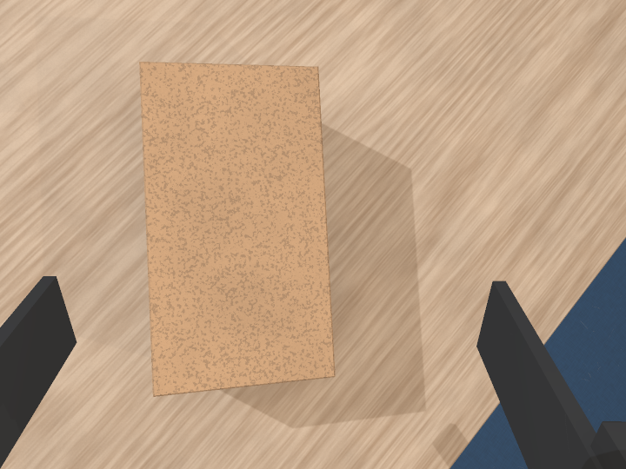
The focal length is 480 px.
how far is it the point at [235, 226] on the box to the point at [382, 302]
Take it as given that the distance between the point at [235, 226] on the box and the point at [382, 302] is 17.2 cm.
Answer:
You said it's 17.2 cm.
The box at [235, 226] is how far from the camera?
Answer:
It's 30 cm away.
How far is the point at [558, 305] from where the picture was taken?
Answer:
45.2 cm from the camera.
